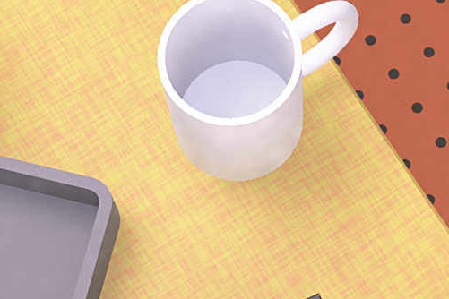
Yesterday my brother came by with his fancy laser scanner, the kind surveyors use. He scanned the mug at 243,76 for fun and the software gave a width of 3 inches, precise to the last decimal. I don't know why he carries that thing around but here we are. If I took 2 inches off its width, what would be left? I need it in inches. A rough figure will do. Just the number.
1

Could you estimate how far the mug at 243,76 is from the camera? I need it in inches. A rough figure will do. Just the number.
36

